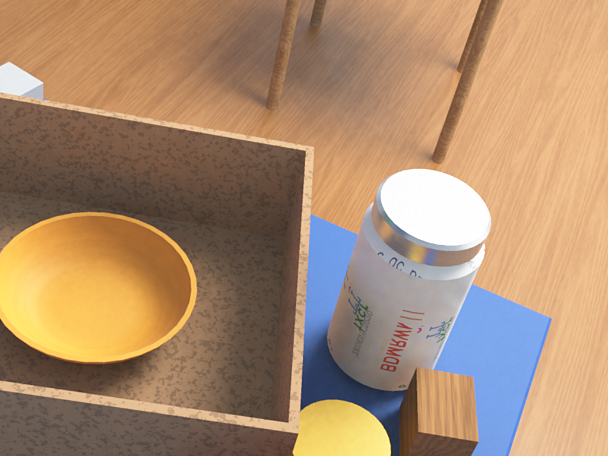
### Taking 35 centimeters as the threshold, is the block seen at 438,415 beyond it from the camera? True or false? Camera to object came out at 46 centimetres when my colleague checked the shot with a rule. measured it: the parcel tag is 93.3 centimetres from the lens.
True.

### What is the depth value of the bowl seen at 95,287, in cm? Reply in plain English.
The depth is 51.3 centimeters.

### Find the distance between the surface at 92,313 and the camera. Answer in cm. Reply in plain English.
The camera is 50 centimeters from the surface at 92,313.

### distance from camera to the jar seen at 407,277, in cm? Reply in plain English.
It's 44.6 centimeters away.

